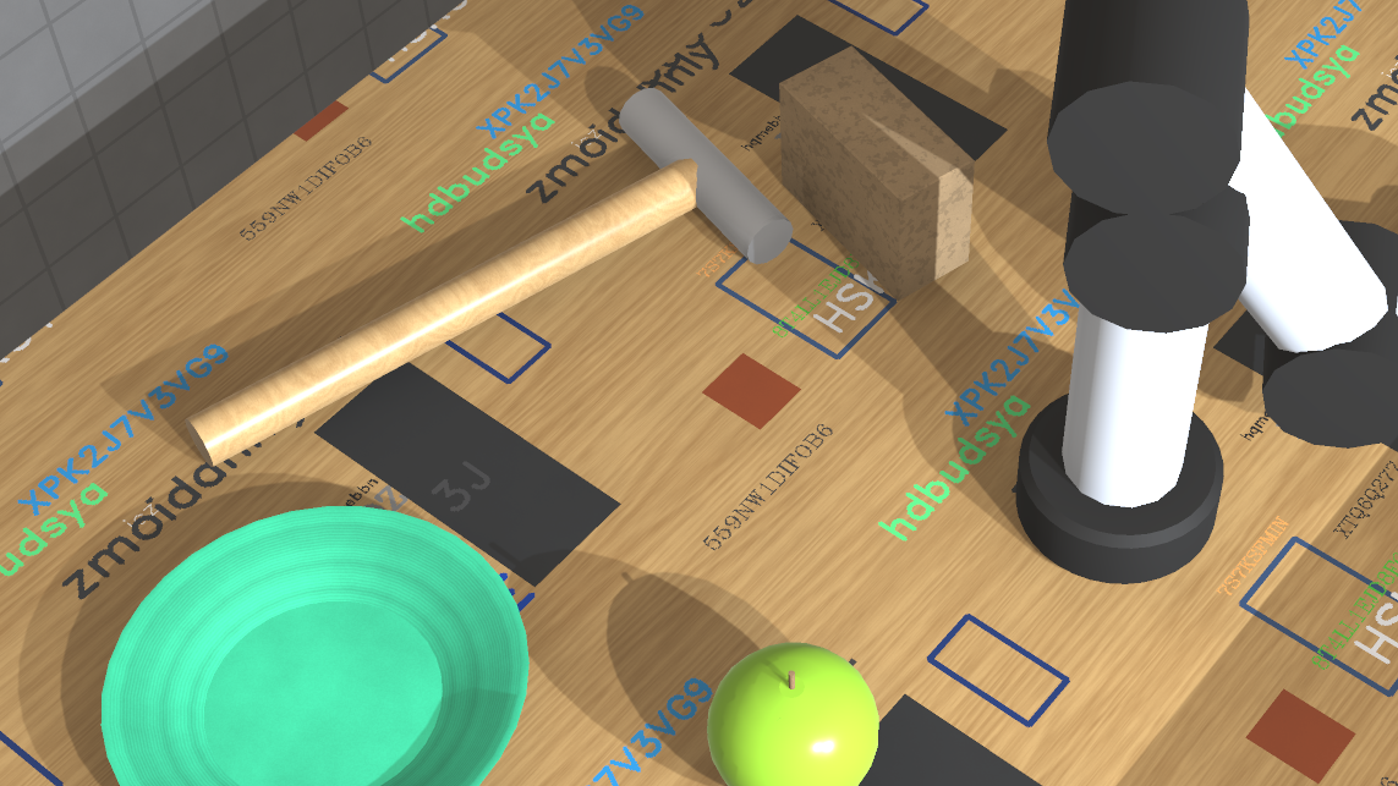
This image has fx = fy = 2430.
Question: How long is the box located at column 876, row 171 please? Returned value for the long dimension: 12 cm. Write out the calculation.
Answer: Physical size = 12.0 cm, as given
So the length is 12.0 cm.
